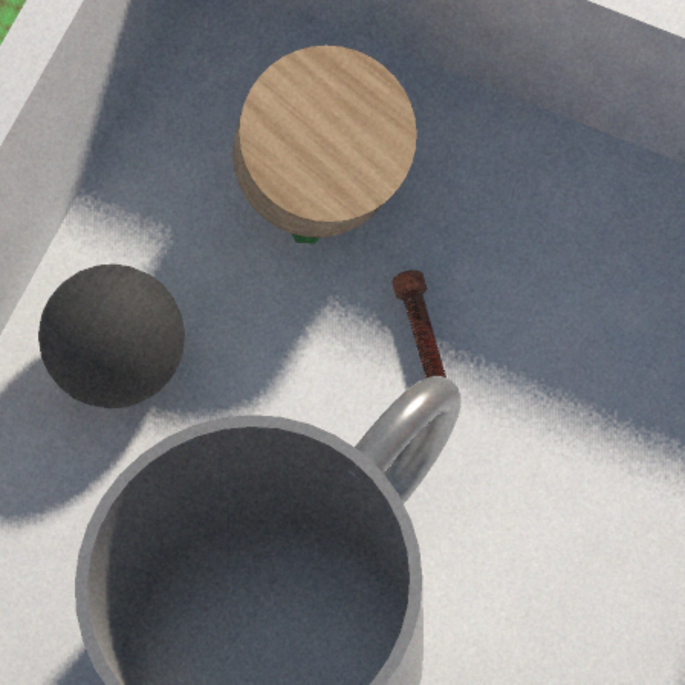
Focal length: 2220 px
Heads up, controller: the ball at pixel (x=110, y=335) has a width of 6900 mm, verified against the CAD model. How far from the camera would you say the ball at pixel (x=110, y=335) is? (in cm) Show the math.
6900 mm can't be right, so I'll go by the picture.
Actual size ≈ 3.9 cm
Edge pixels: (38, 335), (184, 335)
Size in the image = 184 - 38 = 146 px
Depth = focal length * actual size / size in the image = 2220 * 3.9 / 146 = 59.3 cm
